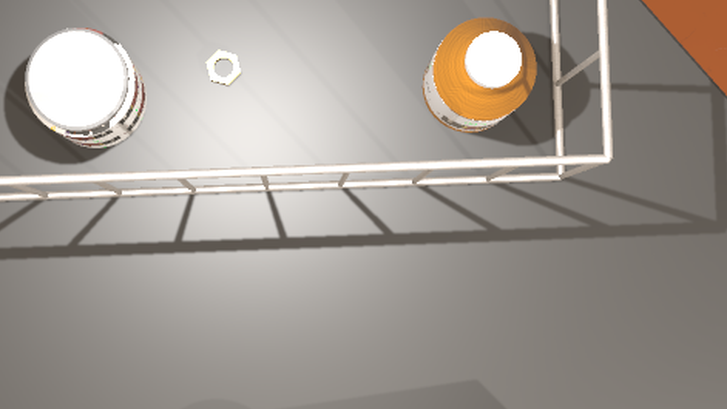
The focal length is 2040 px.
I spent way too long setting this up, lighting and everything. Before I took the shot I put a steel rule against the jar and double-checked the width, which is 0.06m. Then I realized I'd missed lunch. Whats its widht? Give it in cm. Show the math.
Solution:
True size ≈ 6.0 cm (from the question)
So the width is 6.0 cm.
